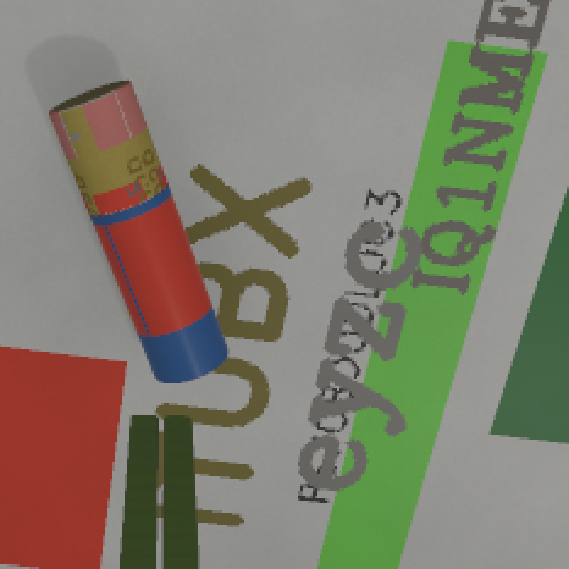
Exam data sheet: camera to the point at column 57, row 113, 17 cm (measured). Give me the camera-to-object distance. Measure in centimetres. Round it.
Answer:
17 cm.
